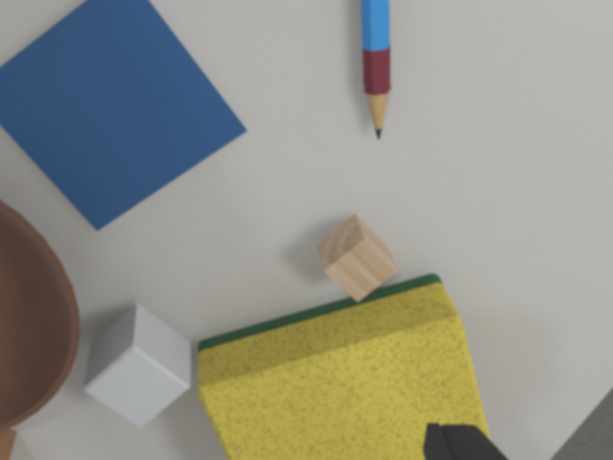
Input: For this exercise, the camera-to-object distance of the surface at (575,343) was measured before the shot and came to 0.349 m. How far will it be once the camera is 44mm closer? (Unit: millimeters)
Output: 305mm
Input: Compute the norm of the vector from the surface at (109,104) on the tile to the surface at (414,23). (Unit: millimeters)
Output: 108mm
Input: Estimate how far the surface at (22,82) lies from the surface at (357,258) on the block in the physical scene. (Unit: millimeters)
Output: 135mm
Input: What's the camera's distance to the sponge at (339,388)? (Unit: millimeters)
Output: 304mm
